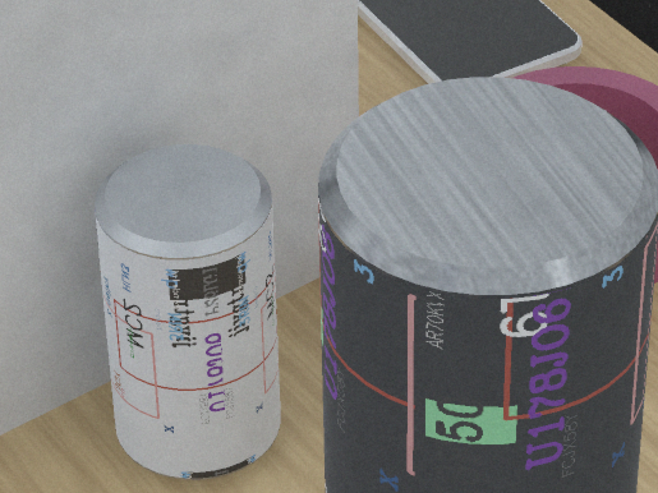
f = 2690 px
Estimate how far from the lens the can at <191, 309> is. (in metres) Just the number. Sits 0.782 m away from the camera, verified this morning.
0.782
